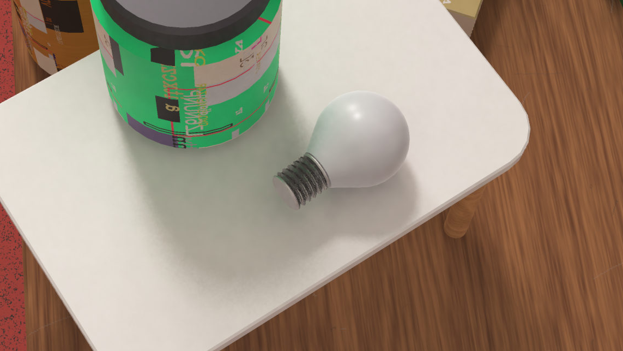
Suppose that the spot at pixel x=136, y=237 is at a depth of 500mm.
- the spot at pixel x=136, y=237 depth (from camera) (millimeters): 500
